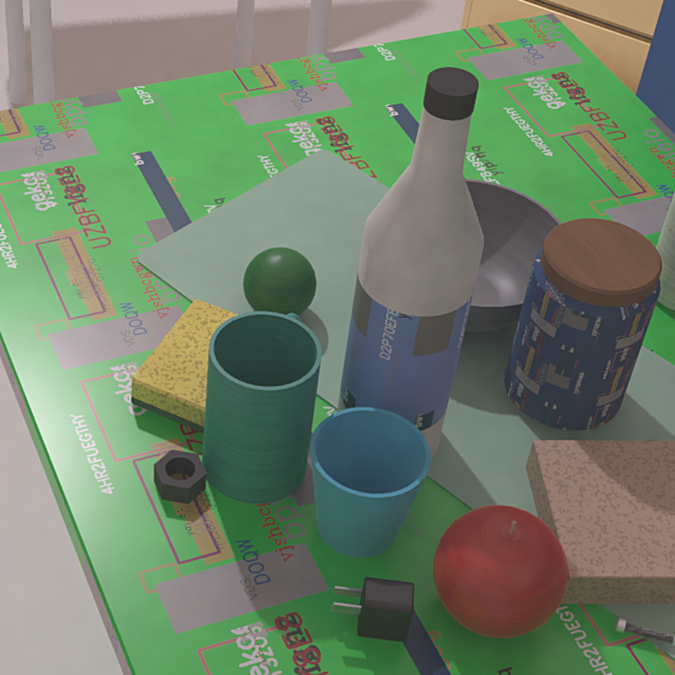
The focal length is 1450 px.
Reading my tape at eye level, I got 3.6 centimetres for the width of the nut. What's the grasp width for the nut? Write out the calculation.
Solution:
Physical size ≈ 3.6 cm (as stated)
So the width is 3.6 cm.
